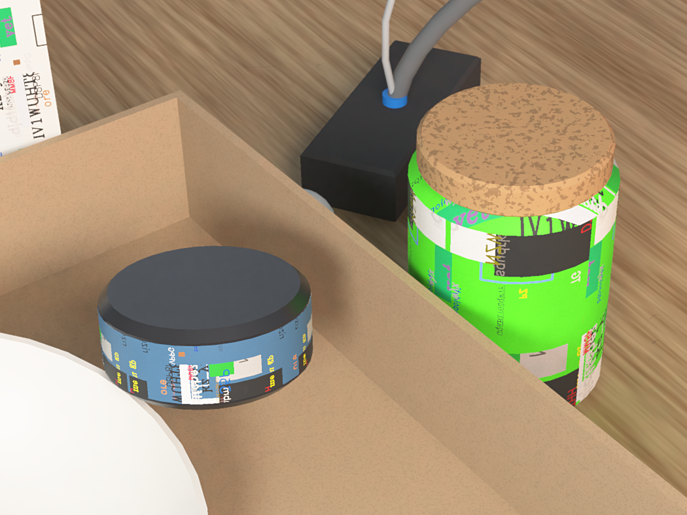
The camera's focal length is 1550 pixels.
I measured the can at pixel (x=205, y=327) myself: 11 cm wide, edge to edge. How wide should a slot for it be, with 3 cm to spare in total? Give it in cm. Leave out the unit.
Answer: 14
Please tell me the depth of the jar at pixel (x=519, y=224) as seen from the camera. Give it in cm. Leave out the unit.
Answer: 81.9
